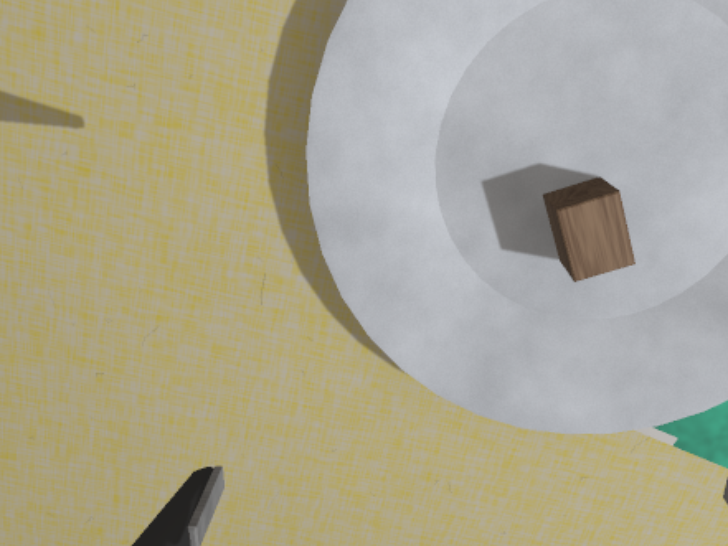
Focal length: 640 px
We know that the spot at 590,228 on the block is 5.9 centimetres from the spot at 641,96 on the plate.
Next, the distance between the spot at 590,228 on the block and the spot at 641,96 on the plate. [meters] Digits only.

0.059

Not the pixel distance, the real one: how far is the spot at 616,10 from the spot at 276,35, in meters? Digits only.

0.132

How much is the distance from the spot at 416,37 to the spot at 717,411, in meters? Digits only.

0.224

